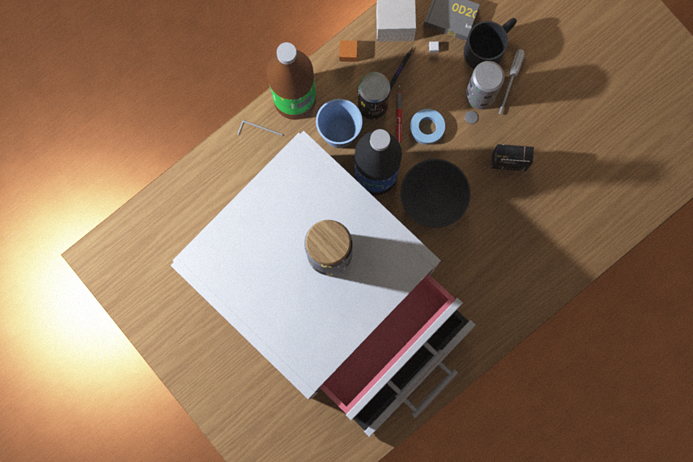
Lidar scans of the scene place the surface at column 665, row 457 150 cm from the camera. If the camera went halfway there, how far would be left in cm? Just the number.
75
